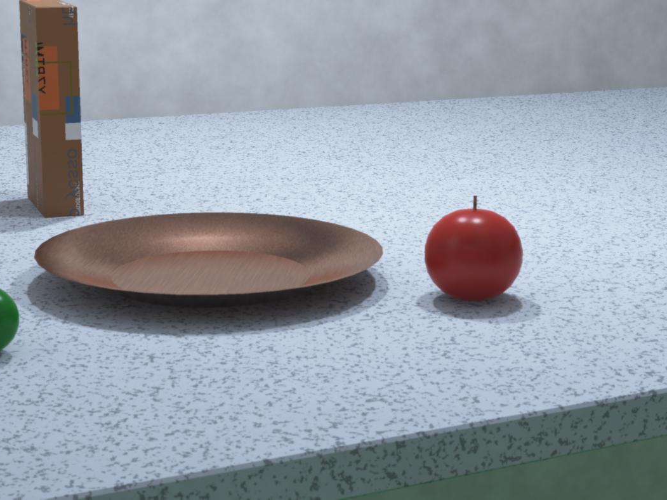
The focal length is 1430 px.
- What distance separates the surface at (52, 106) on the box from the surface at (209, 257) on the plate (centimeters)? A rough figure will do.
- 23 centimeters
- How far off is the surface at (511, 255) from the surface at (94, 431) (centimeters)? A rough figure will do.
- 35 centimeters
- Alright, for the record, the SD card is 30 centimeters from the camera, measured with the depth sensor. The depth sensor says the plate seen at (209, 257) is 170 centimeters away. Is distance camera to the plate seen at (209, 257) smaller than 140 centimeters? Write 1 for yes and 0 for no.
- 0
